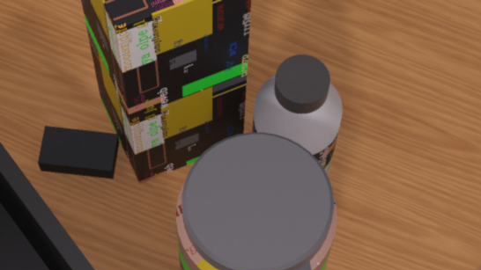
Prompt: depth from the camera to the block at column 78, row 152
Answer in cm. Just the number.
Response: 73.4

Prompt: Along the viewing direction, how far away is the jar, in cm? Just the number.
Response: 58.8

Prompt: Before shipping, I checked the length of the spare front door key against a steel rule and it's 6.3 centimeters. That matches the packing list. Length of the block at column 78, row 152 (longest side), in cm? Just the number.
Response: 4.7

